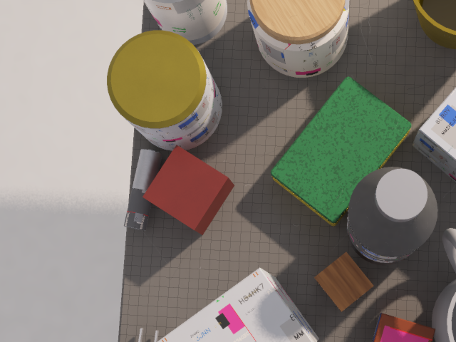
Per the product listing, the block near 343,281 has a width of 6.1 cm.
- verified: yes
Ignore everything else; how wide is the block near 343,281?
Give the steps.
True size ≈ 6.1 cm (from the question)
No estimate is needed, so the answer is 6.1 cm.
